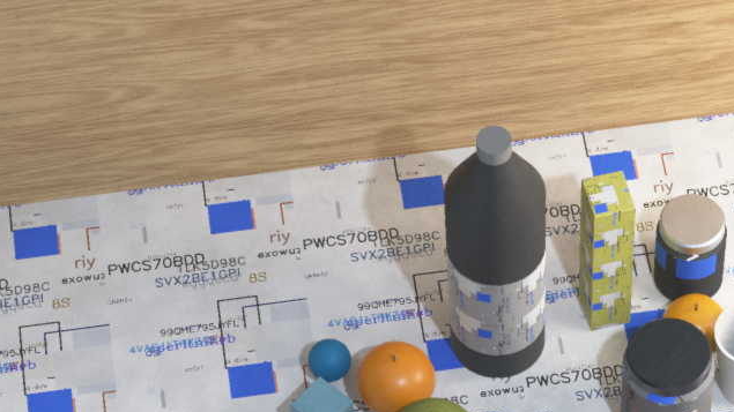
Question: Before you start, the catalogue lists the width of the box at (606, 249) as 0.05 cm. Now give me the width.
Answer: About 0.05 m, going by the photo. Is 0.05 cm a typo?

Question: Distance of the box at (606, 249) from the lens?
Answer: I'd say 2.69 m.

